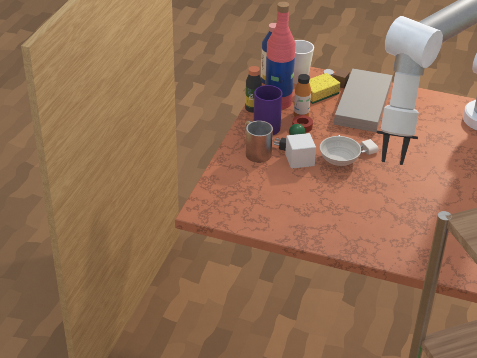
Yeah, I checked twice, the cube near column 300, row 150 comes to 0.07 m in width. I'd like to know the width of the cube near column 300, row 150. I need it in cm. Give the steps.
Actual size ≈ 7.0 cm, as given
Answer: 7.0 cm
